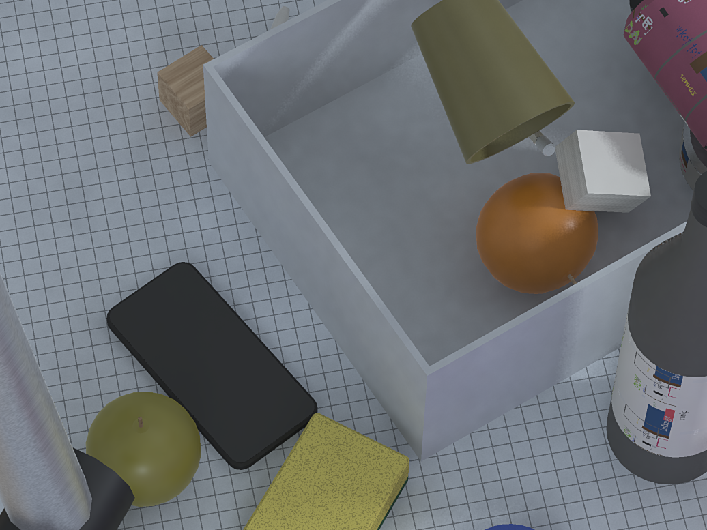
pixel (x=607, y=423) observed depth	1.9 m.
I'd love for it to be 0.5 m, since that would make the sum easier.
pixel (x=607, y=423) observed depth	1.9 m.
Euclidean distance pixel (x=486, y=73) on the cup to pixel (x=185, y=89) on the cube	0.2 m.
